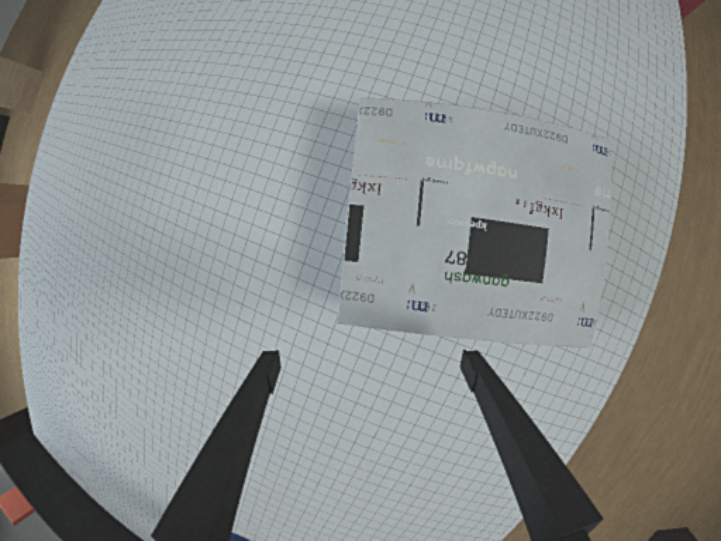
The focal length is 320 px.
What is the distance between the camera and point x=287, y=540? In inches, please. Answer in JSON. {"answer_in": 11.7}
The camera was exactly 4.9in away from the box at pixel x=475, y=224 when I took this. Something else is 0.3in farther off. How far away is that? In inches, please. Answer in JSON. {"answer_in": 5.2}
